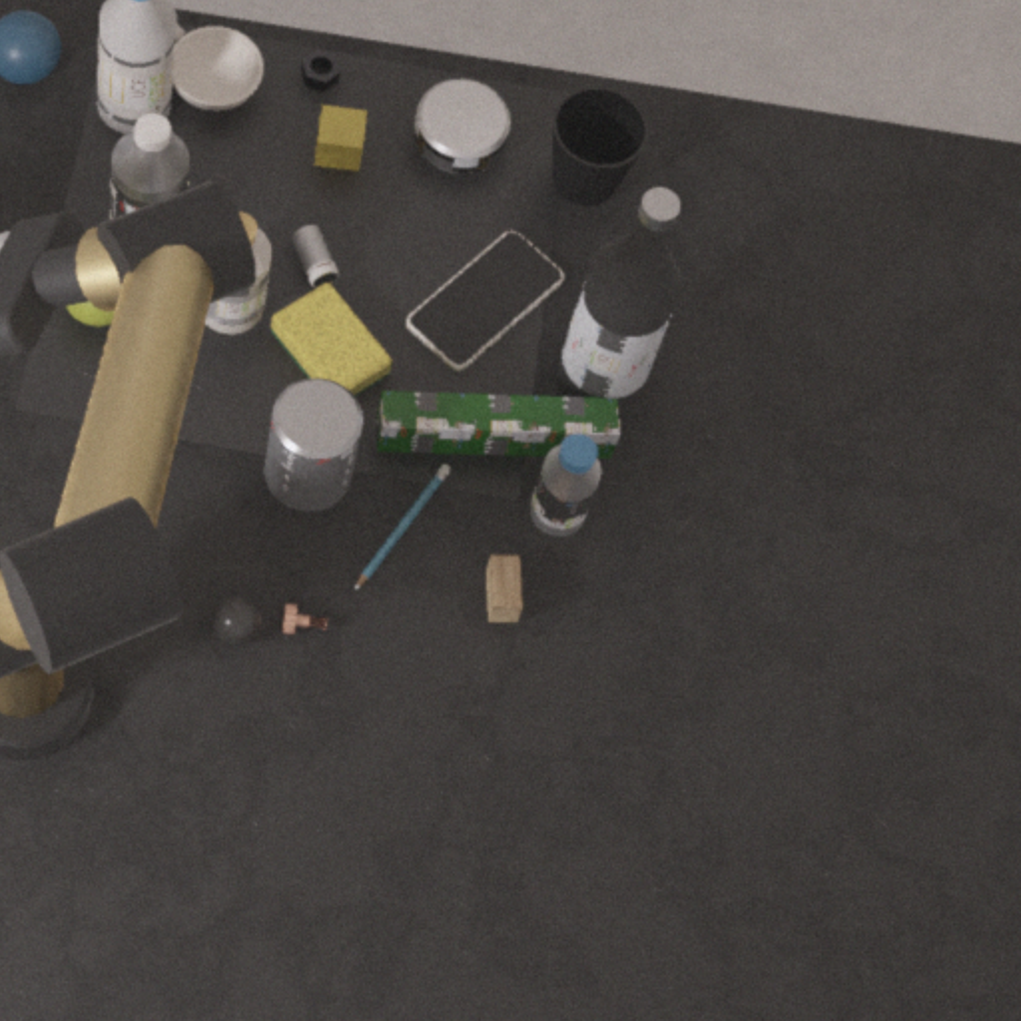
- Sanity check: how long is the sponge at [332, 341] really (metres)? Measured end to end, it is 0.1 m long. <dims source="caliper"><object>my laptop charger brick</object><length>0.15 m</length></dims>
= 0.1
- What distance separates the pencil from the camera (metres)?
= 2.45
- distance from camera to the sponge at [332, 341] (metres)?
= 2.52
